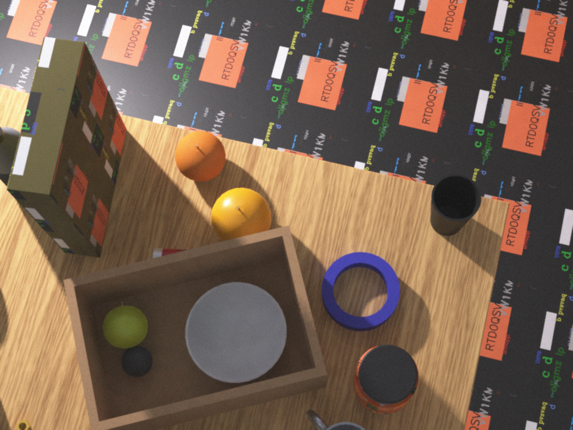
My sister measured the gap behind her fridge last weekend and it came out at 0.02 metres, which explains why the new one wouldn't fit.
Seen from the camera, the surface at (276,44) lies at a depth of 2.28 metres.
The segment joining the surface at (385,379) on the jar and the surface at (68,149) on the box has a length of 0.48 metres.
